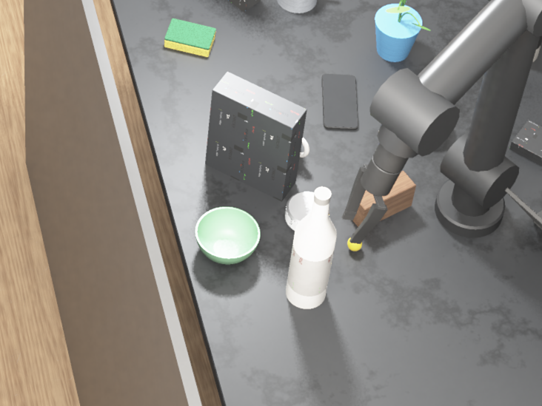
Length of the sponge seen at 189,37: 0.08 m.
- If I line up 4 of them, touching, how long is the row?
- 0.32 m
